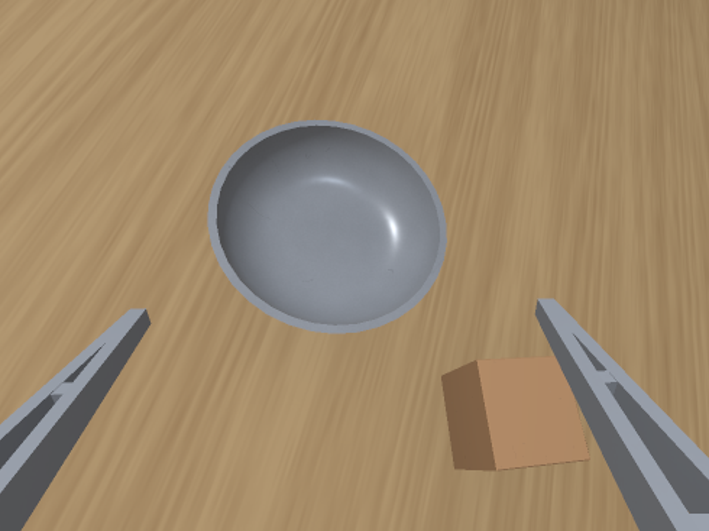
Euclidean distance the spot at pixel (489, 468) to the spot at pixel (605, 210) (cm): 15.8
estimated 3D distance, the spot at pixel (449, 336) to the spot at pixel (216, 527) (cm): 10.7
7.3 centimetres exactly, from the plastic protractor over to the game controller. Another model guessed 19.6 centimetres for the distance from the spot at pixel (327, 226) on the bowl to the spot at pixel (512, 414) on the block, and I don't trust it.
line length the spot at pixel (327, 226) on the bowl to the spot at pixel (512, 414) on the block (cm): 10.1
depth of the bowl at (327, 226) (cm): 19.3
